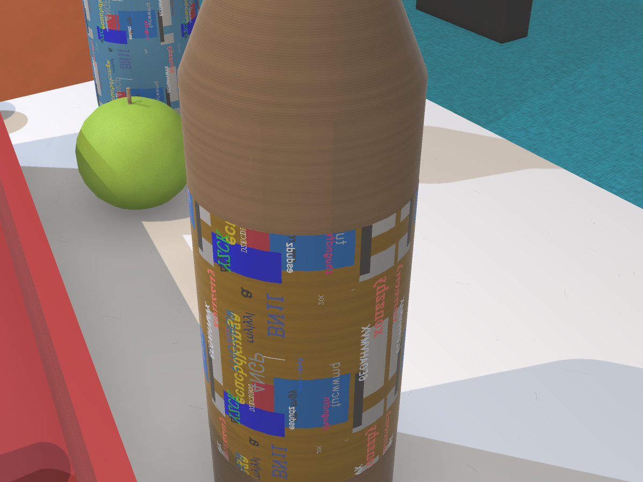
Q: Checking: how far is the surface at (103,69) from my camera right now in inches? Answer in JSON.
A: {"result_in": 21.5}
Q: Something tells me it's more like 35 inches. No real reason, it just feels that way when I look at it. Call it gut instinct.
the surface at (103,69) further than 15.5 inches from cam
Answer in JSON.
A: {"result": true}
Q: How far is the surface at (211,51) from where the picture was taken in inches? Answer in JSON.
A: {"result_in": 8.9}
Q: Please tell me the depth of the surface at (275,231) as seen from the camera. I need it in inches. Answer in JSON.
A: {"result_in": 9.5}
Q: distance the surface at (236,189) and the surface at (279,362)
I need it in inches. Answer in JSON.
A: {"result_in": 2.5}
